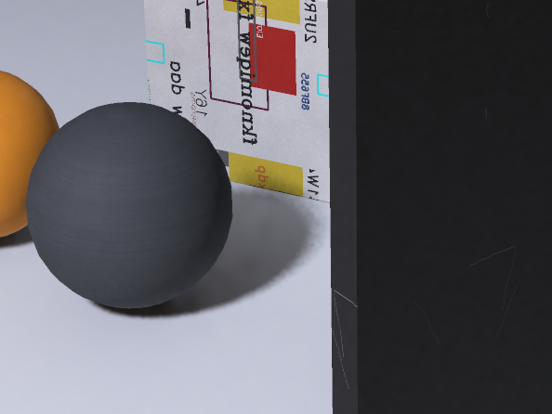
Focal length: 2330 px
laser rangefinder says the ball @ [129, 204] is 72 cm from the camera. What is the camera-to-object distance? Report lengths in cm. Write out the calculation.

Depth ≈ 72.0 cm (given)
There's nothing to calculate: the depth is 72.0 cm.
